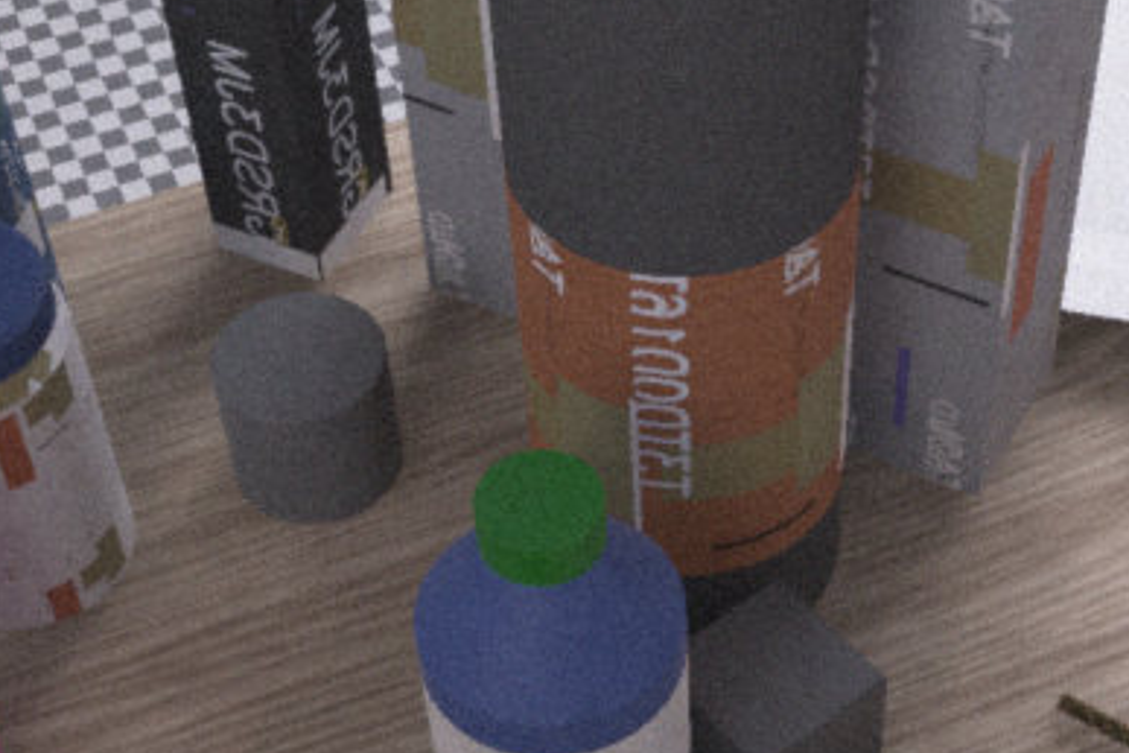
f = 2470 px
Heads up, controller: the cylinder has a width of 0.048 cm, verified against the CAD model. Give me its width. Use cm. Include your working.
0.048 cm can't be right, so I'll go by the picture.
Depth ≈ 70.9 cm
Endpoints: (227, 428), (391, 387)
Size in pixels = √((391 − 227)² + (428 − 387)²) = 169 px
Real size = depth × size in pixels ÷ focal length = 70.9 × 169 ÷ 2470 = 4.9 cm
